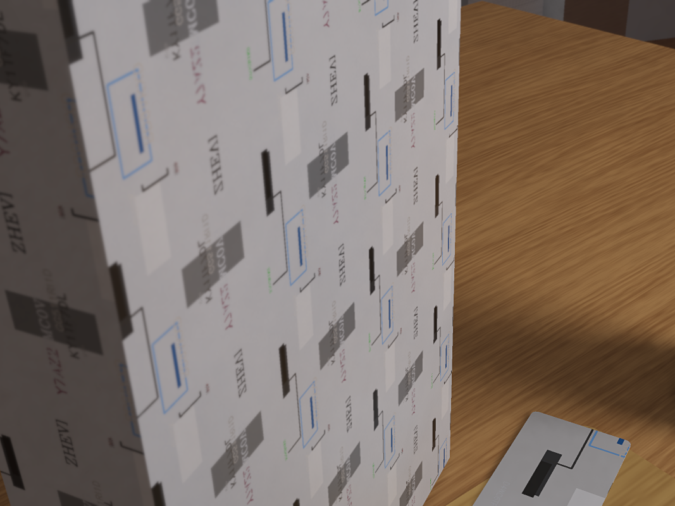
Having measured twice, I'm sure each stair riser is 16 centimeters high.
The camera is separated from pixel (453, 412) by 51 centimeters.
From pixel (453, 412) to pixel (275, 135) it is 30 centimeters.
